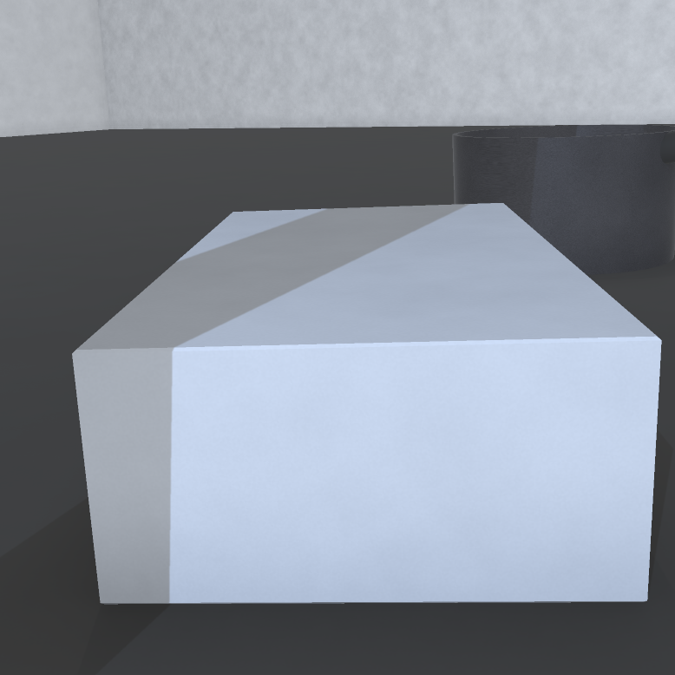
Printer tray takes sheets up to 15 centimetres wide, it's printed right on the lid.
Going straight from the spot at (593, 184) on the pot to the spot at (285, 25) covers 295 centimetres.
